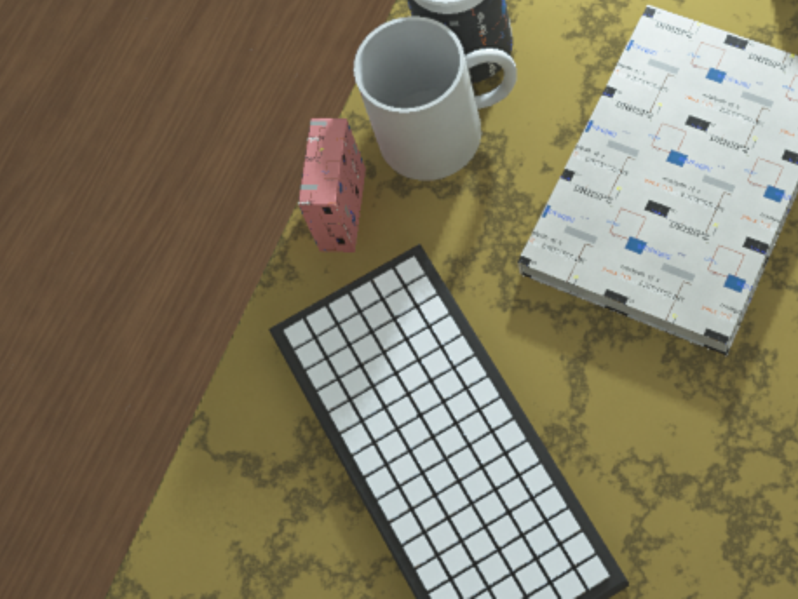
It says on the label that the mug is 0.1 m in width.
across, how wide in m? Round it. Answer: 0.1 m
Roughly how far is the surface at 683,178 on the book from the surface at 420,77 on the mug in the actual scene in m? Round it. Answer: 0.2 m
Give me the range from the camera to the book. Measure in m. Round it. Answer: 1.2 m
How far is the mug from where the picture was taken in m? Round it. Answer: 1.3 m
